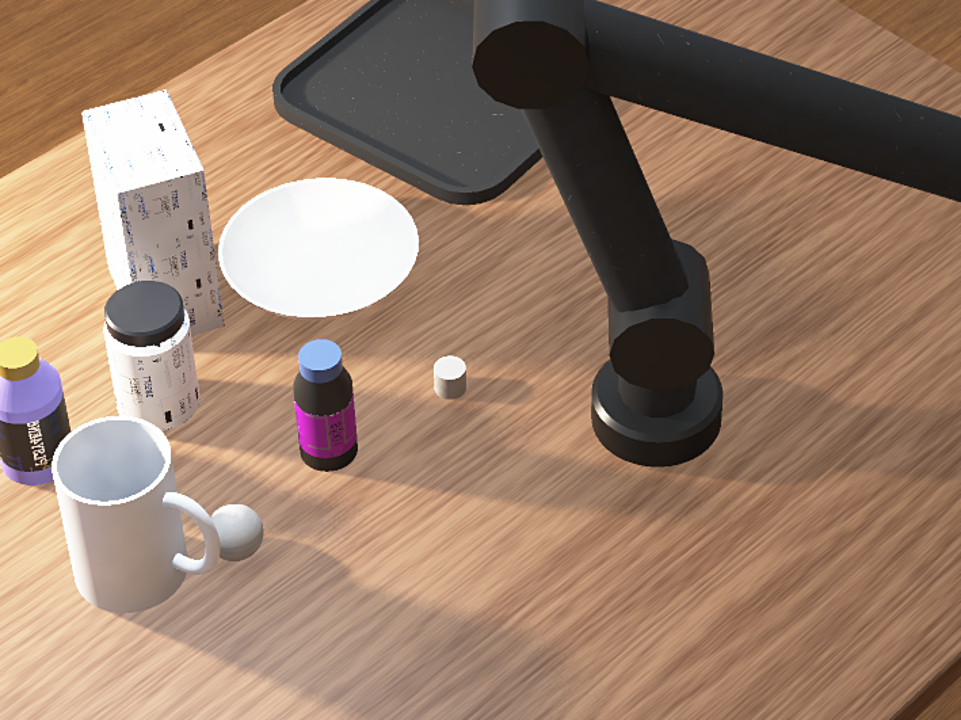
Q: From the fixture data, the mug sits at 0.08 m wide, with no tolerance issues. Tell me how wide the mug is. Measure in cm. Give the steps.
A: Real span ≈ 8.0 cm, as given
So the width is 8.0 cm.
